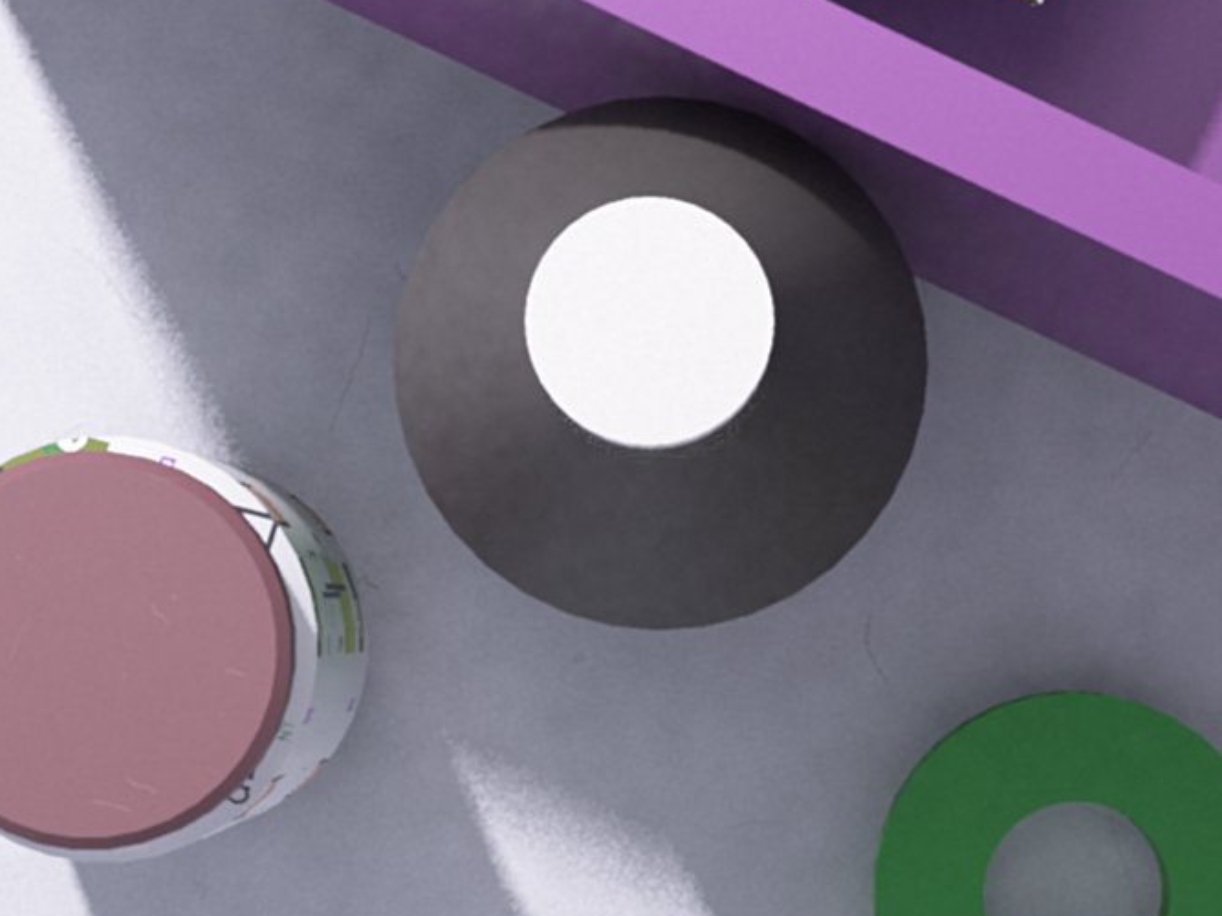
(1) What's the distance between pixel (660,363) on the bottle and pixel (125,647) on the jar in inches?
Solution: 7
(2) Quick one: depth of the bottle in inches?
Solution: 26.7
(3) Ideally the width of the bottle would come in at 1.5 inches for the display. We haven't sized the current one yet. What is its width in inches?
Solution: 2.9
